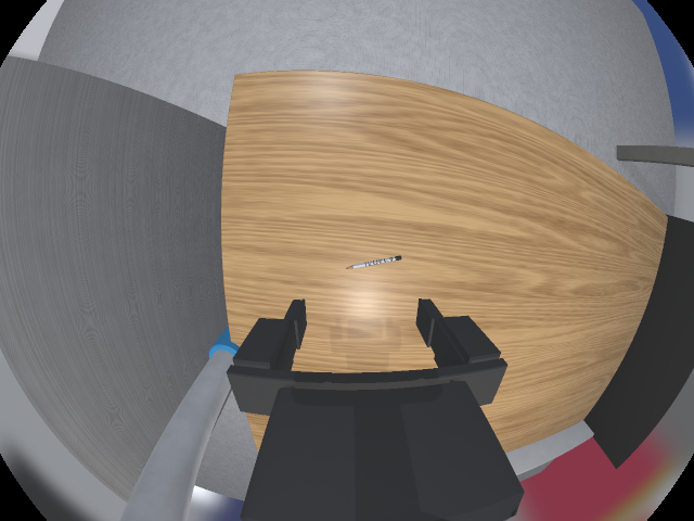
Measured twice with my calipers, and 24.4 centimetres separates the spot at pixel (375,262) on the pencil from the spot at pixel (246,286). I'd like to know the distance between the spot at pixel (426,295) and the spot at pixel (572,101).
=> 199.8 centimetres
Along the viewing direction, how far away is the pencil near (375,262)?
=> 42.1 centimetres
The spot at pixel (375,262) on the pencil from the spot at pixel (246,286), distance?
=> 24.4 centimetres
